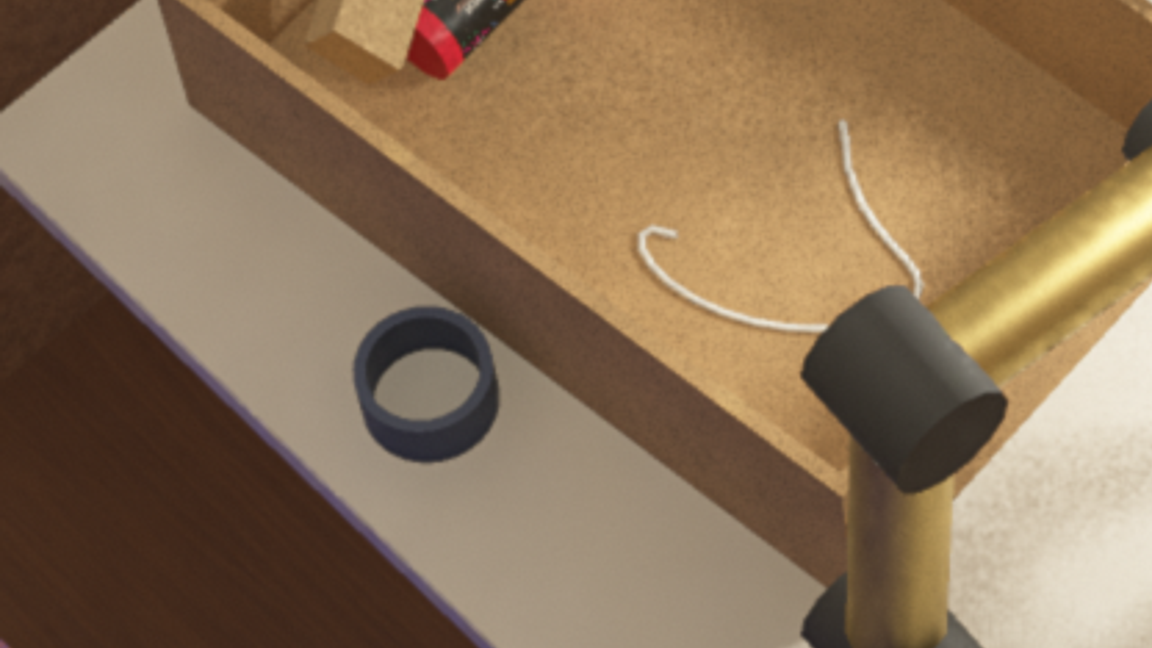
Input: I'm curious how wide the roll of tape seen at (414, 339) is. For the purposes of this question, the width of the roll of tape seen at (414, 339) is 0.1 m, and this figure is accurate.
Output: 0.1 m
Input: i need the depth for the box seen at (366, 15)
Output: About 4.15 m
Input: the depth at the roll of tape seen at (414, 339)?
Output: About 4.14 m
